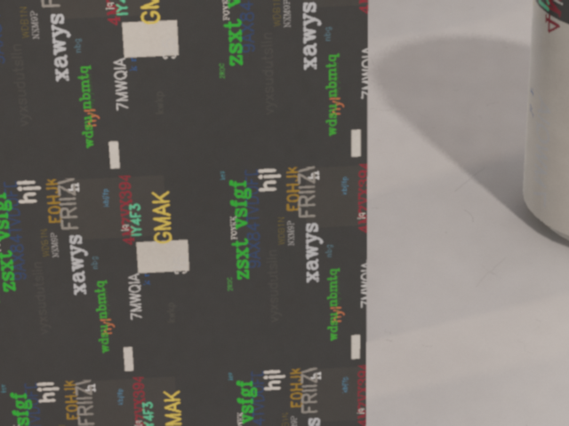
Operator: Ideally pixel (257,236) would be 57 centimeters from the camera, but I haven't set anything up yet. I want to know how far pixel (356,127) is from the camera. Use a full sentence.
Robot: The range from the camera to pixel (356,127) is 42.3 centimeters.
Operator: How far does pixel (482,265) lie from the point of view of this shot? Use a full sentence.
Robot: Seen from the camera, pixel (482,265) lies at a depth of 61.6 centimeters.
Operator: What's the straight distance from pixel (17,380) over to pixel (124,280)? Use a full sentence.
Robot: The direct distance between pixel (17,380) and pixel (124,280) works out to 4 centimeters.
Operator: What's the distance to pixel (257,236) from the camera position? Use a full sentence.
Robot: The range from the camera to pixel (257,236) is 43.5 centimeters.
